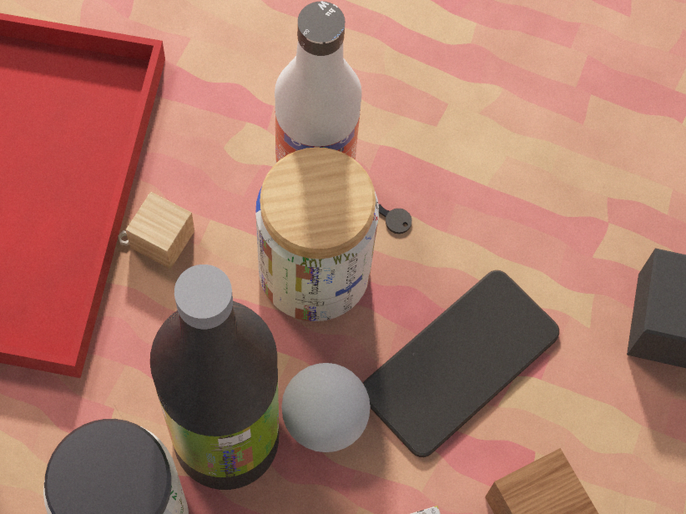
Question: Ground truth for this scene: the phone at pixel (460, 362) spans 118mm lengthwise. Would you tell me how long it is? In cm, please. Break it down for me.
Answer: Actual size ≈ 11.8 cm, as given
No estimate is needed, so the answer is 11.8 cm.
